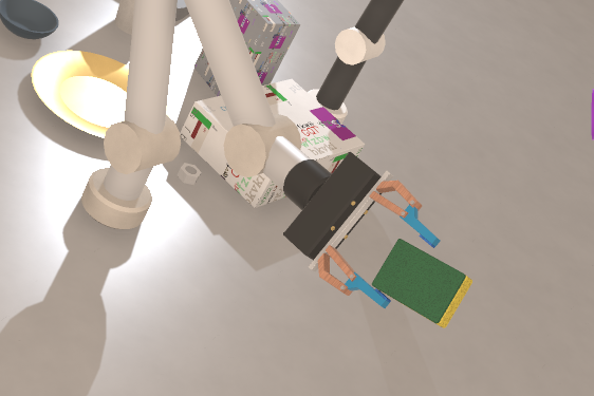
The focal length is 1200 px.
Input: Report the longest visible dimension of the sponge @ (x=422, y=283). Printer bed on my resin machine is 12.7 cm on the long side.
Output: around 8.8 cm
